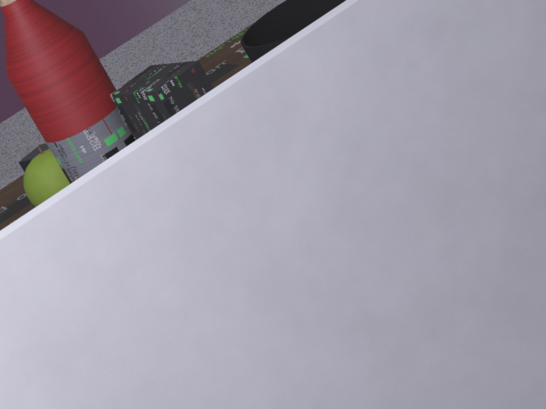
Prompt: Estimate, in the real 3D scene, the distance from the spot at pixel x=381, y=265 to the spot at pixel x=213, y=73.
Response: Just about 0.93 meters.

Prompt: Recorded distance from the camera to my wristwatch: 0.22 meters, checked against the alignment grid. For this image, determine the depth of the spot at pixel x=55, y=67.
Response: That's 1.81 meters.

